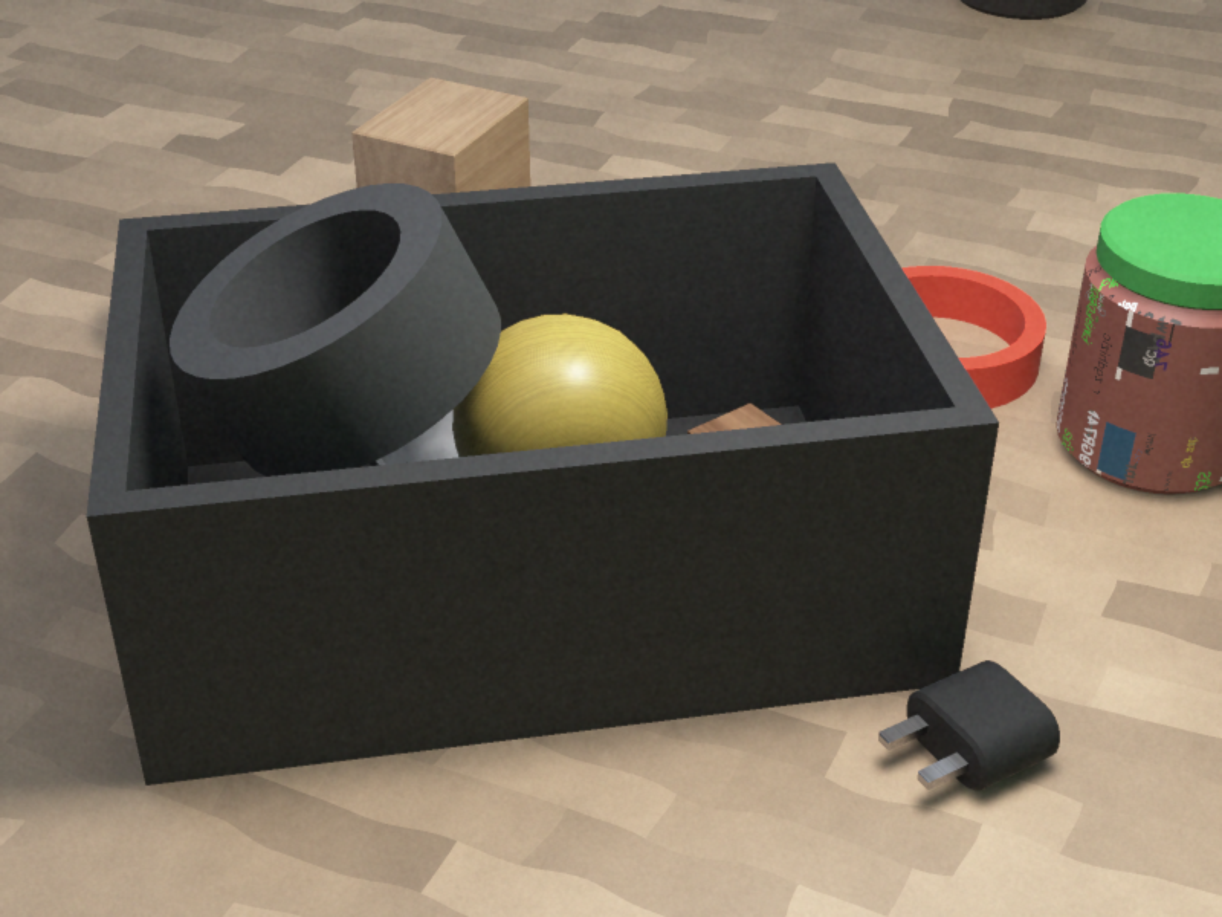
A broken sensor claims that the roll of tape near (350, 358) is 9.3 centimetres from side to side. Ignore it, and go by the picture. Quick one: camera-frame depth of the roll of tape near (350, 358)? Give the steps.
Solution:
Actual size: about 10.3 cm
Edge pixels: (212, 413), (466, 254)
Size in the image = sqrt((466 - 212)^2 + (413 - 254)^2) = 300 px
Focal length: about 1740 px
Depth = focal length * actual size / size in the image = 1740 * 10.3 / 300 = 59.7 cm
